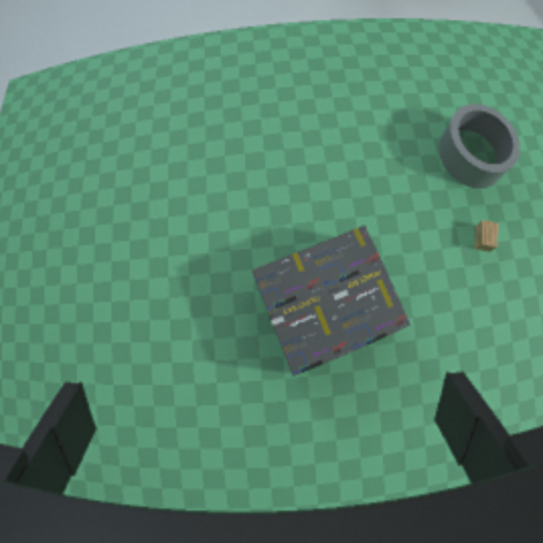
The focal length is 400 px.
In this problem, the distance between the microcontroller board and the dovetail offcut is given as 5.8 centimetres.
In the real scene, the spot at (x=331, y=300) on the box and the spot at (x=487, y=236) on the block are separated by 20.6 centimetres, point to point.
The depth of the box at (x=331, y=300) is 37.3 centimetres.
